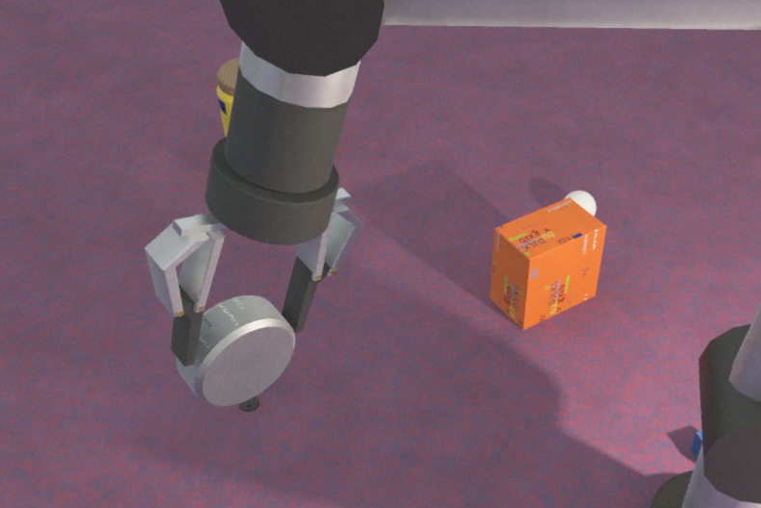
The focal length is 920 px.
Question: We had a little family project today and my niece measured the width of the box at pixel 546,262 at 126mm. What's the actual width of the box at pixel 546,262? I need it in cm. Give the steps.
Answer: Actual span ≈ 12.6 cm (as stated)
There's nothing to calculate: the width is 12.6 cm.
